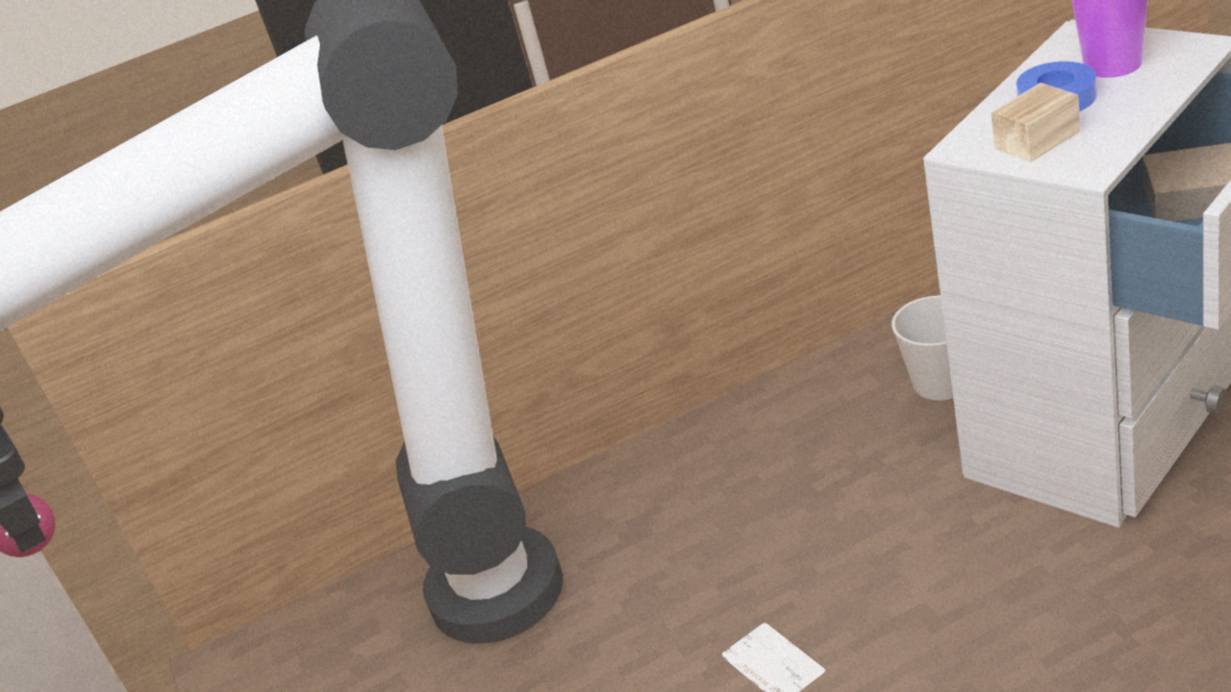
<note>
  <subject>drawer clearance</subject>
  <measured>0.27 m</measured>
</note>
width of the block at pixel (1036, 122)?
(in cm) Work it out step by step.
Distance ≈ 126.1 cm
Edge pixels: (1020, 95), (1052, 148)
Size in the image = √((1052 − 1020)² + (148 − 95)²) = 62 px
Focal length ≈ 1500 px
Real size = distance × size in the image ÷ focal length = 126.1 × 62 ÷ 1500 = 5.2 cm
